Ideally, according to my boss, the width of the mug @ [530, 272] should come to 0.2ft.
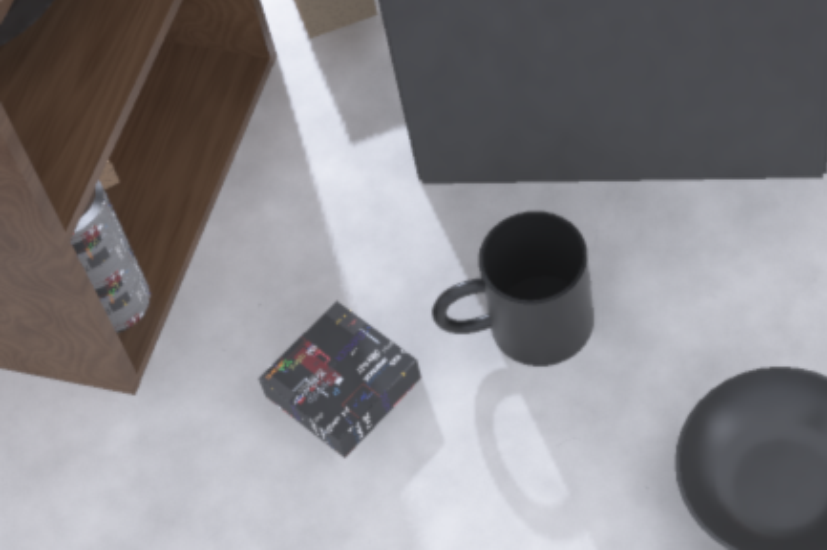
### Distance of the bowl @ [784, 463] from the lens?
I'd estimate 4.2ft.

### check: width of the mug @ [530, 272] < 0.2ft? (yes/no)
No

